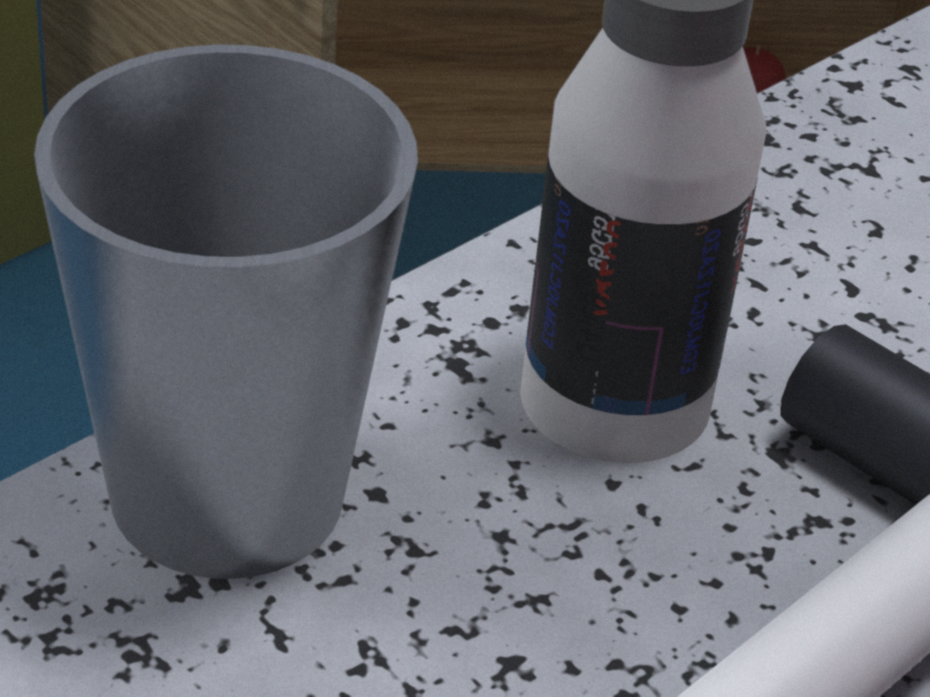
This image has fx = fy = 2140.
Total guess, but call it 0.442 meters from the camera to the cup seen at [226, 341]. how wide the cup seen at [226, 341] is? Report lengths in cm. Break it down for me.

Distance ~ 42.9 cm
Opposite edges: (60, 273), (377, 343)
Apparent size = sqrt((377 - 60)**2 + (343 - 273)**2) = 325 px
Physical size = distance * apparent size / focal length = 42.9 * 325 / 2140 = 6.5 cm
